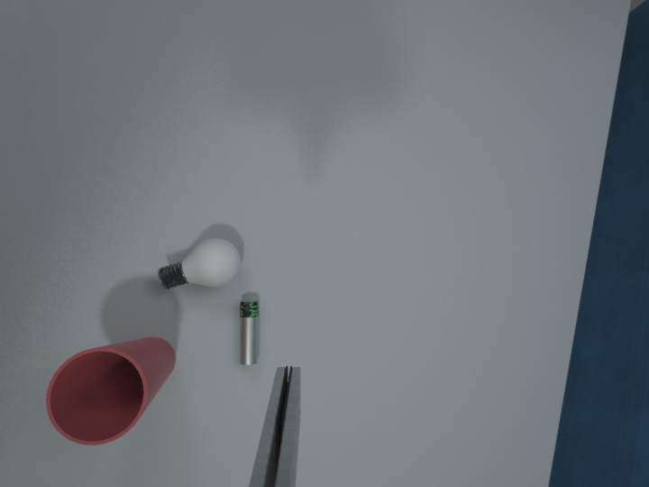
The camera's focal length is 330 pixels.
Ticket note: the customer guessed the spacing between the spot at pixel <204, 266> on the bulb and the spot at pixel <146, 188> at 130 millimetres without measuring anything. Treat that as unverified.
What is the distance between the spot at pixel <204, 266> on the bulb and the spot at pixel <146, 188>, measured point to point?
That's roughly 136 millimetres.
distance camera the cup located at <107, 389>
The depth is 329 millimetres.
